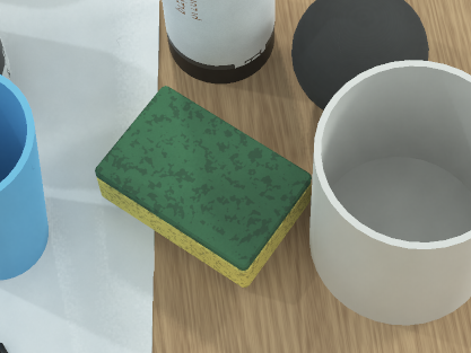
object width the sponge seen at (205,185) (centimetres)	6.1
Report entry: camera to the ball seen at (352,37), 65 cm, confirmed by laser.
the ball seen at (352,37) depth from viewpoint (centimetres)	65
